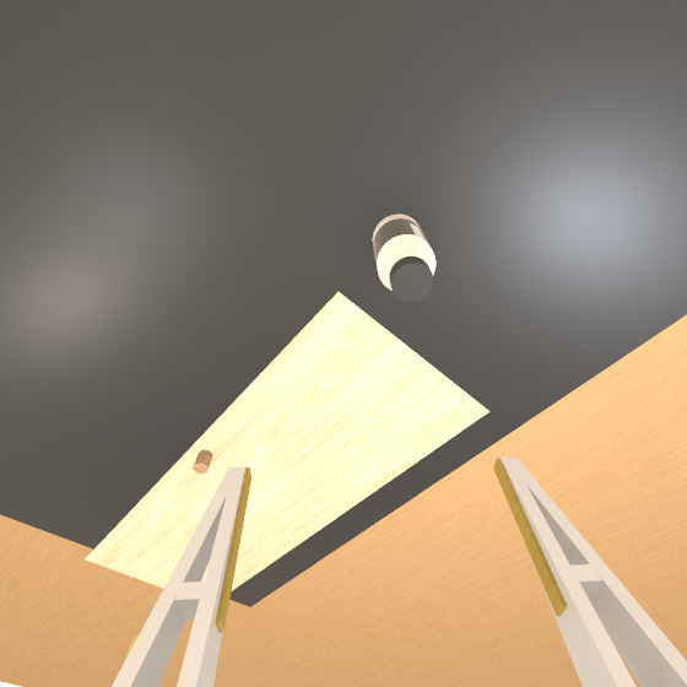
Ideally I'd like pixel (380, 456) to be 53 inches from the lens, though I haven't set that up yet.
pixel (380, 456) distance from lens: 20 inches
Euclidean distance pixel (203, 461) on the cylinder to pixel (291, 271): 11 inches
